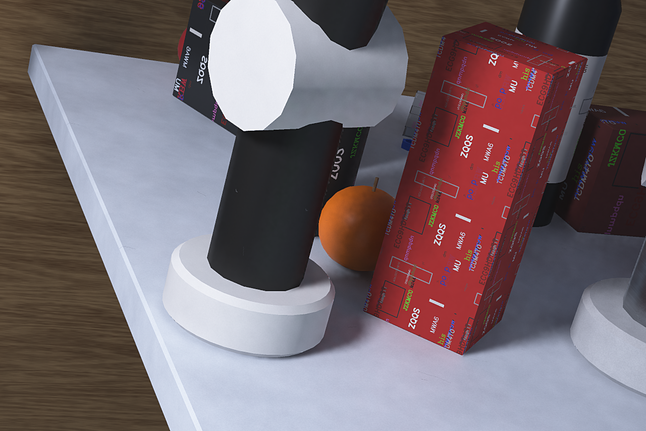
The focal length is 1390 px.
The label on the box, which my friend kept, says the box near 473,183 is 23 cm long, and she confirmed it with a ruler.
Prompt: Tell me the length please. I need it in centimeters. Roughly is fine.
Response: 23 cm.

